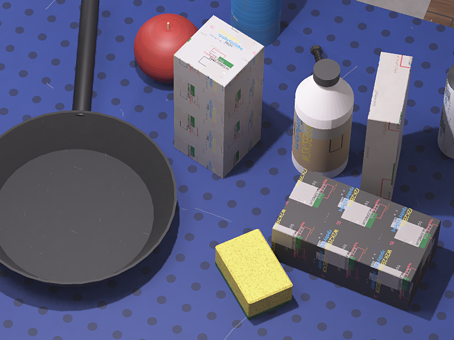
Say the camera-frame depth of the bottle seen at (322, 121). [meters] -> 2.6 m
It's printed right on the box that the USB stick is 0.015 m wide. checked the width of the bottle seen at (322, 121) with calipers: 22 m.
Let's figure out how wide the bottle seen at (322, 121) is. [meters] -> It looks closer to 0.07 m, so I'd double-check that 22 m.
